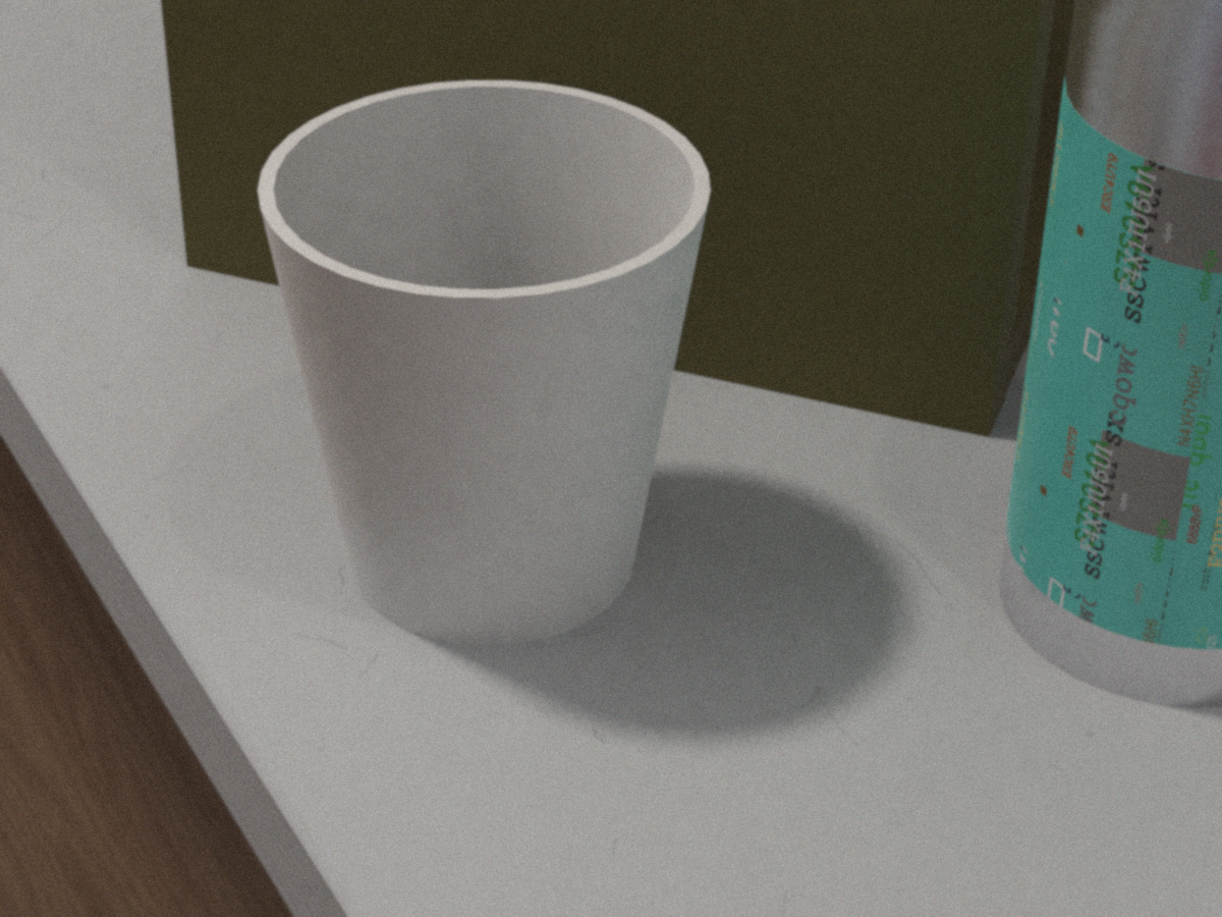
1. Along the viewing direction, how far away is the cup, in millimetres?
The depth of the cup is 457 millimeters.
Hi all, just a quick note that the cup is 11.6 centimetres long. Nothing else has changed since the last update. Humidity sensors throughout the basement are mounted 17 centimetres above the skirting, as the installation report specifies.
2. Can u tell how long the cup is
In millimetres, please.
The overall length of the cup works out to 116 millimeters.
